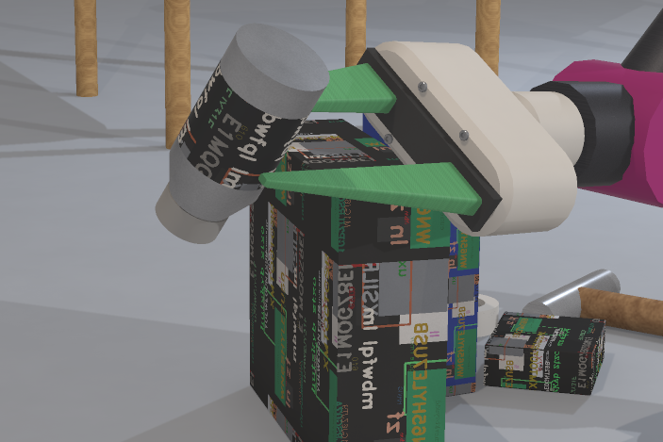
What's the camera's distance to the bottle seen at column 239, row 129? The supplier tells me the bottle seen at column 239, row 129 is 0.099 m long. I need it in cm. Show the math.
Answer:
Actual span = 9.9 cm, as given
Endpoints: (174, 235), (295, 36)
Span in the image = √((295 − 174)² + (235 − 36)²) = 233 px
Focal length ≈ 1740 px
Depth = focal length × actual span / span in the image = 1740 × 9.9 / 233 = 73.9 cm
